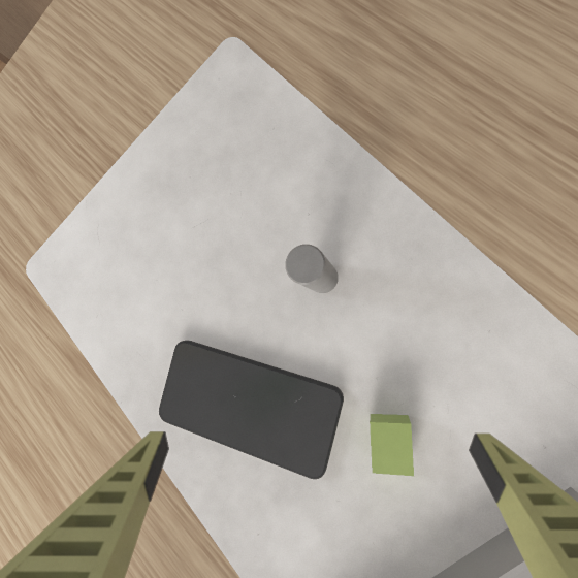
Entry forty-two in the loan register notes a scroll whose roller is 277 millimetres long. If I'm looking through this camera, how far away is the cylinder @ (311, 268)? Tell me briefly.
Approximately 207 millimetres.
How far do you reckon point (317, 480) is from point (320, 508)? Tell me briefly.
It comes to 20 millimetres.
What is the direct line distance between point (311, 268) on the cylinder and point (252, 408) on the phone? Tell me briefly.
About 134 millimetres apart.
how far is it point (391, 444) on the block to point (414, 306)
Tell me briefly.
Around 98 millimetres.
